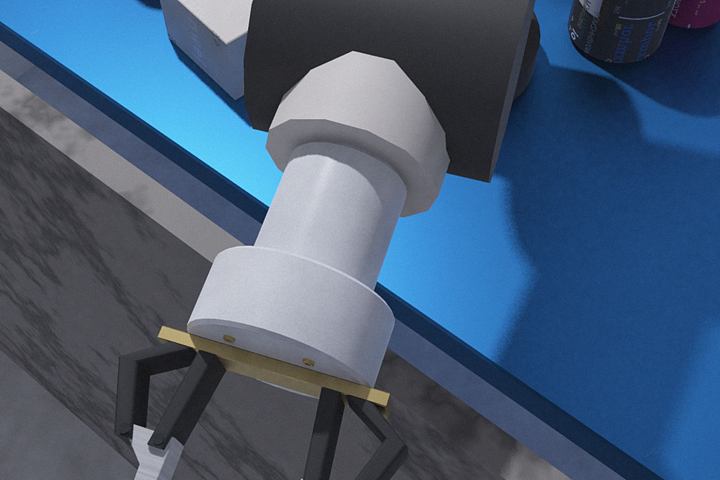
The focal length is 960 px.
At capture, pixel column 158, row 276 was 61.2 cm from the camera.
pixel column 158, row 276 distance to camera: 61.2 cm
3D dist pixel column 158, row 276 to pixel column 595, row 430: 29.3 cm
